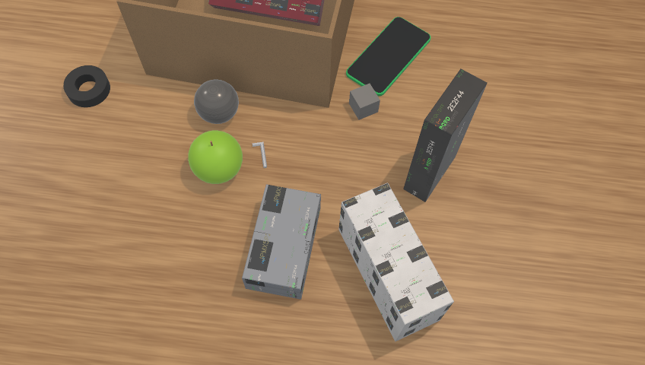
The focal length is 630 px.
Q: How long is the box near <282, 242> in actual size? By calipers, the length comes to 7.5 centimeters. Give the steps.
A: Actual span = 7.5 cm (given)
No estimate is needed, so the answer is 7.5 cm.
